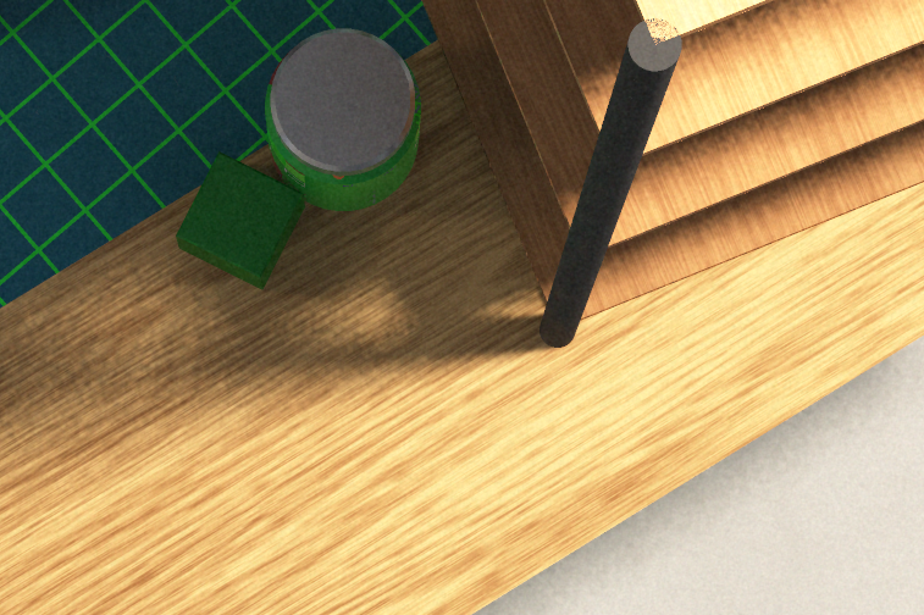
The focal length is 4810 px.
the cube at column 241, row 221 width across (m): 0.04
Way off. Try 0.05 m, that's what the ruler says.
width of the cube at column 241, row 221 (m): 0.05
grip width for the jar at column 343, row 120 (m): 0.07
